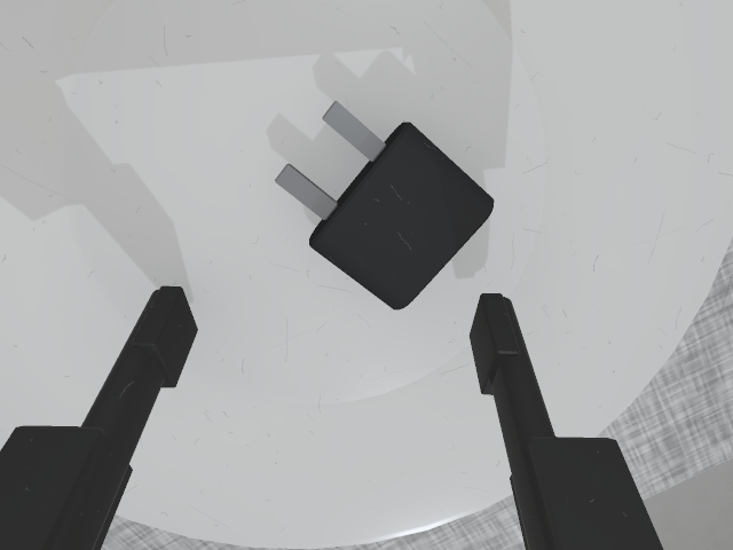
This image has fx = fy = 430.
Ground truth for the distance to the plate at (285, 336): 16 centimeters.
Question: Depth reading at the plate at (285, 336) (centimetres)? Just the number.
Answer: 16

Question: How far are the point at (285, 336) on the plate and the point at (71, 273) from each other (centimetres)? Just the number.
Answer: 7.4

